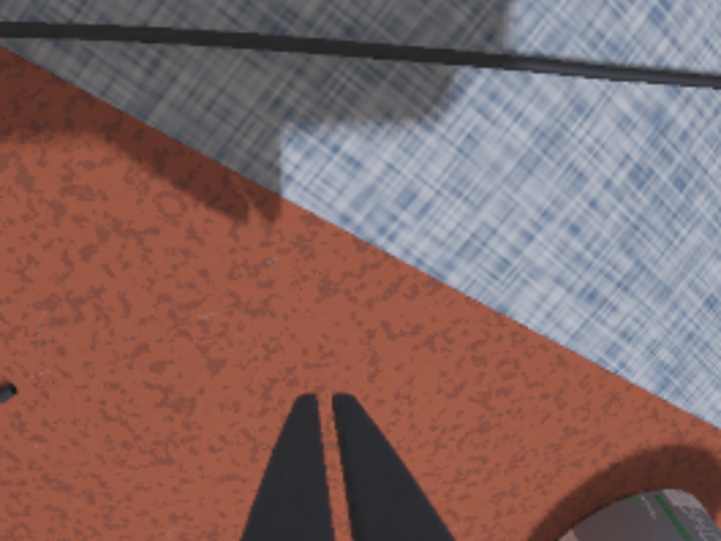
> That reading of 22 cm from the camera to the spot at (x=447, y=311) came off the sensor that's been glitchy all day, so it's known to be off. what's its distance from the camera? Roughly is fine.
About 18 cm.
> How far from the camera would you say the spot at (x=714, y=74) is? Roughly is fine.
About 17 cm.
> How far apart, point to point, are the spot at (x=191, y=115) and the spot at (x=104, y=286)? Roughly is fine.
About 5 cm.
